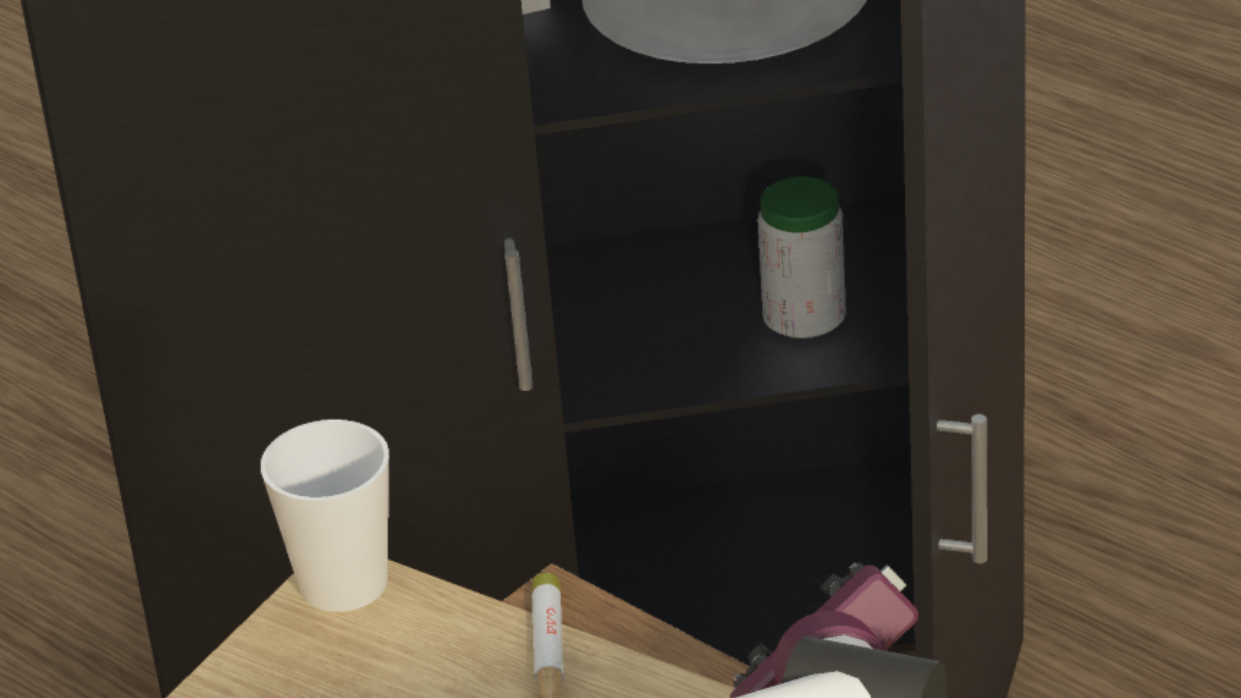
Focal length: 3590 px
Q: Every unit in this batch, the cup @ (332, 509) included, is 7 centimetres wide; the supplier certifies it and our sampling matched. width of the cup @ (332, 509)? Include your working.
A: True span ≈ 7.0 cm (given)
No estimate is needed, so the answer is 7.0 cm.
